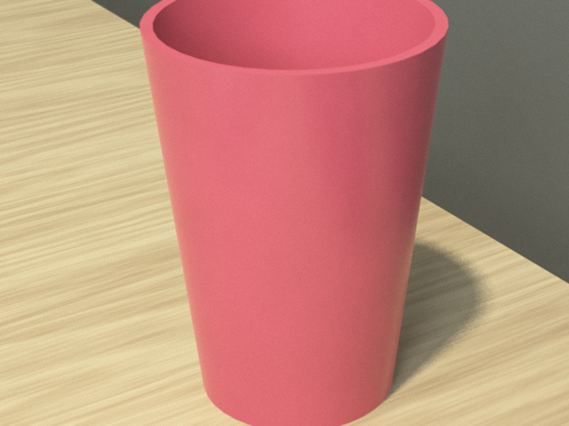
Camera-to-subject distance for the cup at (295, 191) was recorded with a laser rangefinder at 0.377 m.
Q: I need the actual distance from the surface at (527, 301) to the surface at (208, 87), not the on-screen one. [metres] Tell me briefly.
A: Straight line: 0.18 m.
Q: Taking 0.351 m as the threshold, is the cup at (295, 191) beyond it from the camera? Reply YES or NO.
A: YES.
